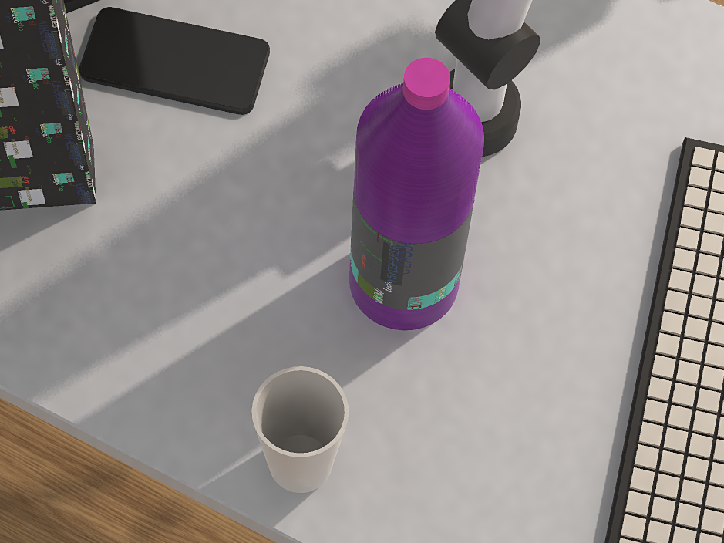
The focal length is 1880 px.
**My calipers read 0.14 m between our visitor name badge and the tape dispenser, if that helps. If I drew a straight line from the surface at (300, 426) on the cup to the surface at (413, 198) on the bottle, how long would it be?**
0.24 m

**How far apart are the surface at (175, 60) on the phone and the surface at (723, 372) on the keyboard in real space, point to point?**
0.52 m

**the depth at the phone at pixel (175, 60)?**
1.58 m

